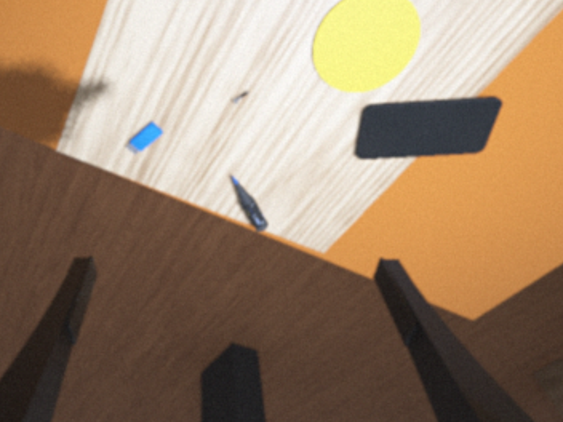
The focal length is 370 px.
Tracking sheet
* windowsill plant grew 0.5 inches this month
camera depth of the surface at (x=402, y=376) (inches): 97.1
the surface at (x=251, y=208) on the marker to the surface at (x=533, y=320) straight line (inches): 86.2
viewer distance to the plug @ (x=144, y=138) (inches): 15
